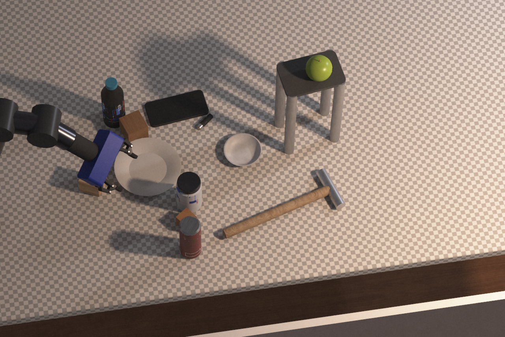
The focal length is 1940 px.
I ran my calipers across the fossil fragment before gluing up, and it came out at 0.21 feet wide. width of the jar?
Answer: 0.2 feet
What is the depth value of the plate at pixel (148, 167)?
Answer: 16 feet
